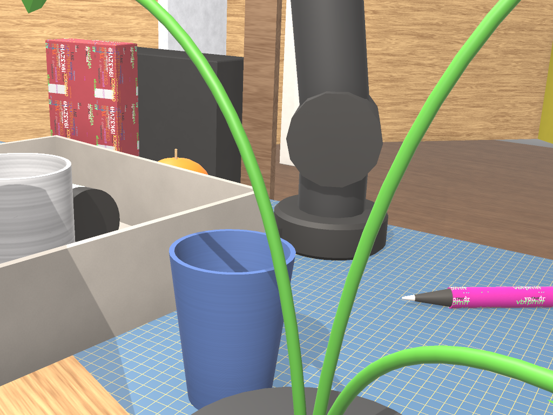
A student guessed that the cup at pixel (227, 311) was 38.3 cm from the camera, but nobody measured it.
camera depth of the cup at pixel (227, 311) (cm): 36.3
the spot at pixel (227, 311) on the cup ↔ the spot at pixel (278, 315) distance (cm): 3.3
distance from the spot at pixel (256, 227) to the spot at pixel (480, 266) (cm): 21.7
